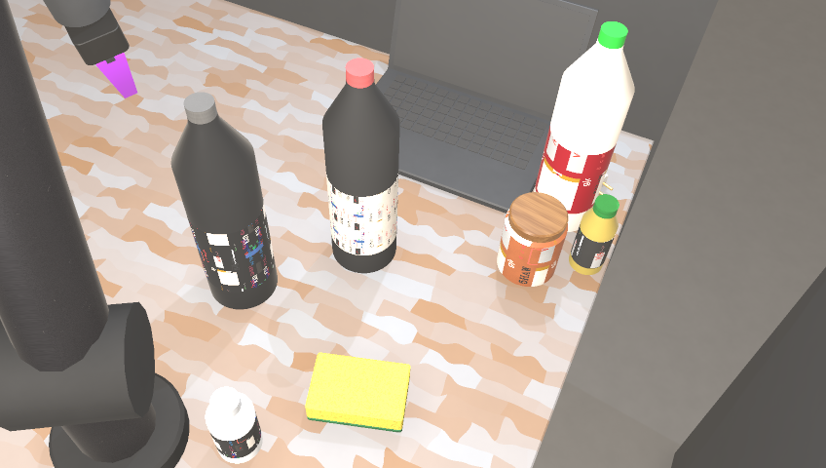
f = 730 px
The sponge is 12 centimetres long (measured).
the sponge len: 12 centimetres
